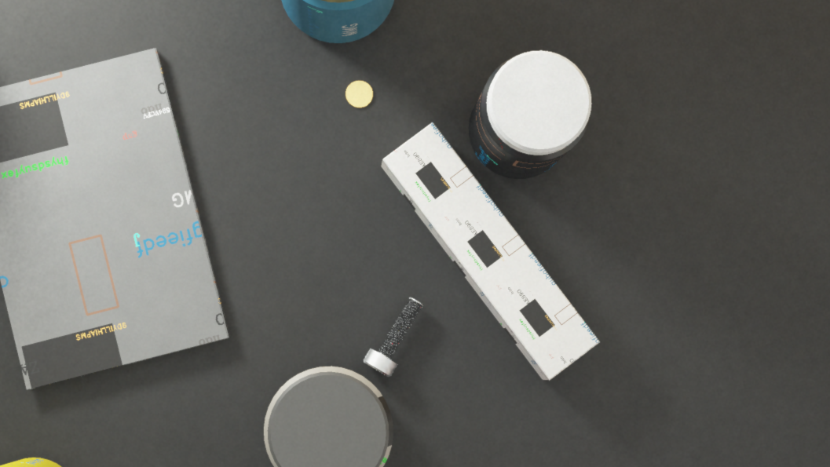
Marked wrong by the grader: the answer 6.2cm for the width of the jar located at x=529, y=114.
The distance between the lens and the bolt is 101.9cm.
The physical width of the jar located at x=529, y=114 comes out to 7cm.
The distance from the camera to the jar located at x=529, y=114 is 93.5cm.
